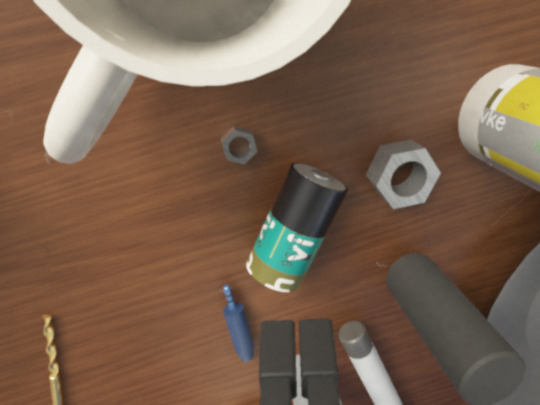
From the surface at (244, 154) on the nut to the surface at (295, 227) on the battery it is 37mm.
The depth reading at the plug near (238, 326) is 203mm.
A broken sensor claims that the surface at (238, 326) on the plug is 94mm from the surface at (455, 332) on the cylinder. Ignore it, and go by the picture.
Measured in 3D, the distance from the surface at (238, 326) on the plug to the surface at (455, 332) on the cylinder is 97mm.
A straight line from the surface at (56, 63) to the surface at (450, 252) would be 197mm long.
